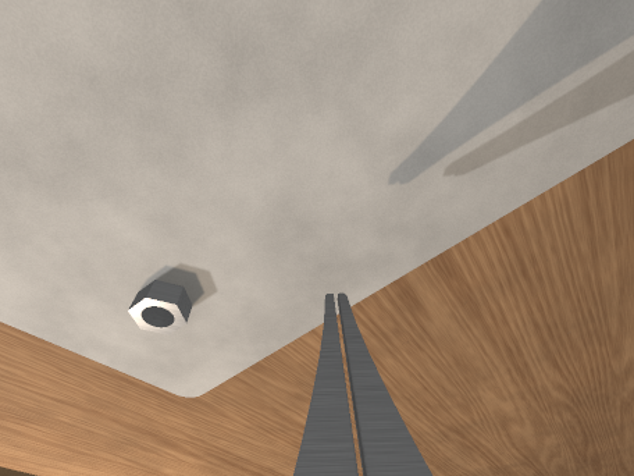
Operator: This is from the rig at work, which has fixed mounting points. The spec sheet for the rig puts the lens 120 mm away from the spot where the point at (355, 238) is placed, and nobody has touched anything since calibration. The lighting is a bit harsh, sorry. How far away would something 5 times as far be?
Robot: 600 mm
